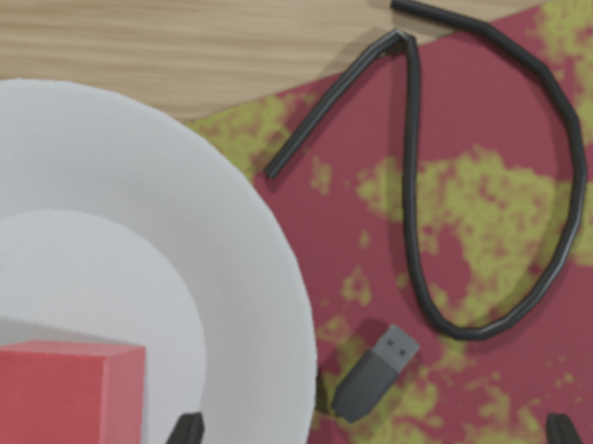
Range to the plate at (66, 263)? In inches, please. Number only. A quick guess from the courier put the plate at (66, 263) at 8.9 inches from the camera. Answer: 10.5
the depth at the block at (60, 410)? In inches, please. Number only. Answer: 8.8
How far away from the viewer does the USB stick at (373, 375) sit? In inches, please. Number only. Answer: 9.7
